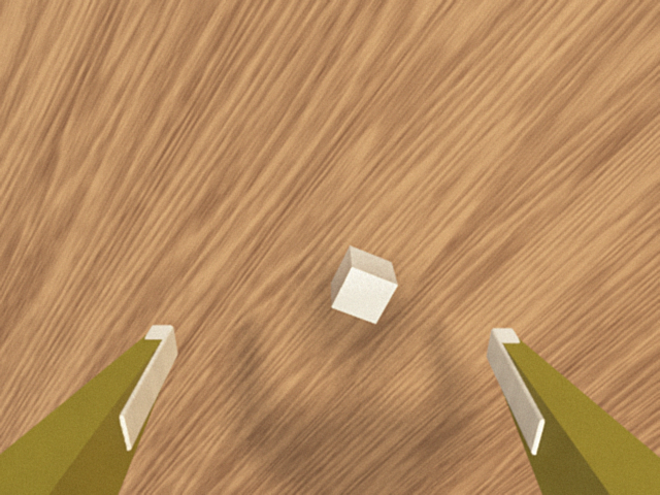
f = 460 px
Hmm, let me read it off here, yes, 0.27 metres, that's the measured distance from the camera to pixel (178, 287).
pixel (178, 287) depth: 0.27 metres.
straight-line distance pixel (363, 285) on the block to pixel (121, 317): 0.152 metres.
